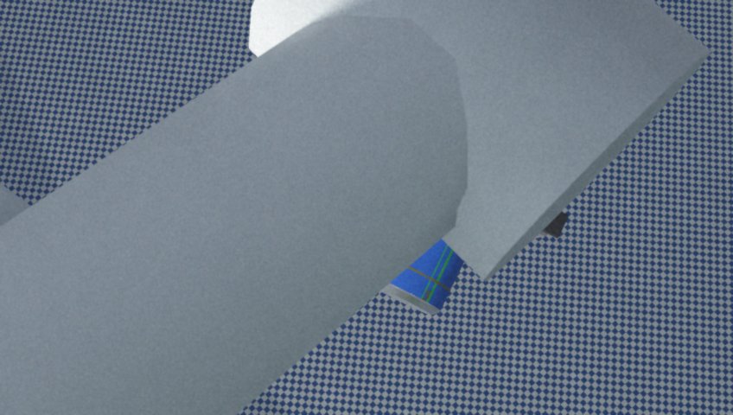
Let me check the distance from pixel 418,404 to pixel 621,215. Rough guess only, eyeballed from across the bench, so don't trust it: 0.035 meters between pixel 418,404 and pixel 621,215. 0.519 meters
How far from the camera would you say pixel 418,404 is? 1.598 meters
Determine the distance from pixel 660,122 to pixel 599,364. 0.488 meters
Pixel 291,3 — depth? 0.266 meters
